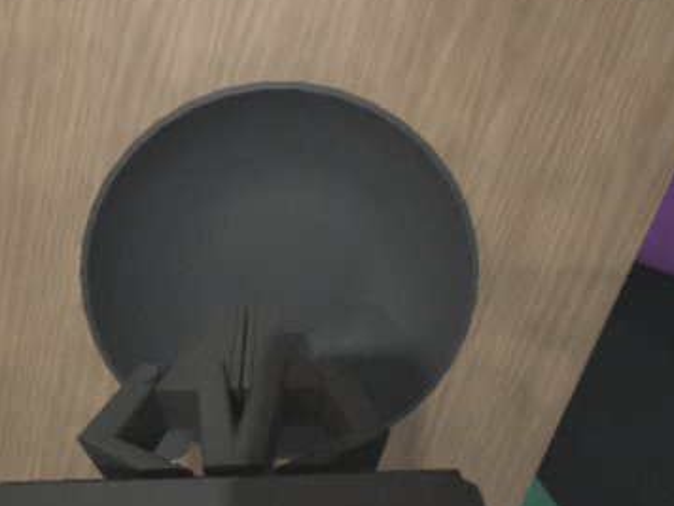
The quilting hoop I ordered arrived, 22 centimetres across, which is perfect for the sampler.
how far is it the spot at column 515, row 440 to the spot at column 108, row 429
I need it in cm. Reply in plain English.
Around 23.5 centimetres.
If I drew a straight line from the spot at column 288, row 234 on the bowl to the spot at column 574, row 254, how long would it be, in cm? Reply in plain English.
15.1 centimetres
